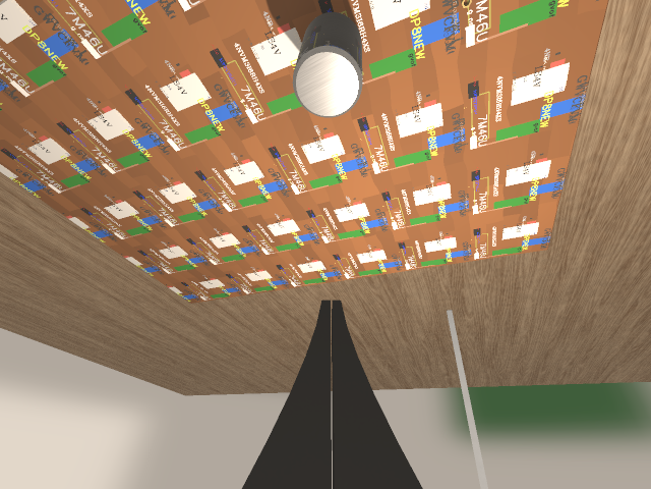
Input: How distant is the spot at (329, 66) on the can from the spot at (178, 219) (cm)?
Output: Roughly 50.4cm.
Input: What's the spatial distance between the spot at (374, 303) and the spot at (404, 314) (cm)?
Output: Roughly 30.5cm.
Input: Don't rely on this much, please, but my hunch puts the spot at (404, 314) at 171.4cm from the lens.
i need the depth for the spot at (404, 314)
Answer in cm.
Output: Roughly 254.6cm.
